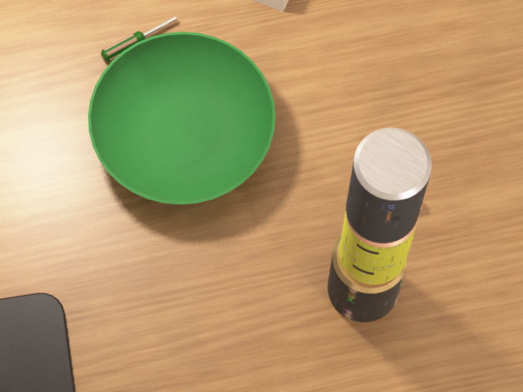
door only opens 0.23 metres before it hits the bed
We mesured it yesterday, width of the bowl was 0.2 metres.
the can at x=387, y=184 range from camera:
1.46 metres
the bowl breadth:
0.2 metres
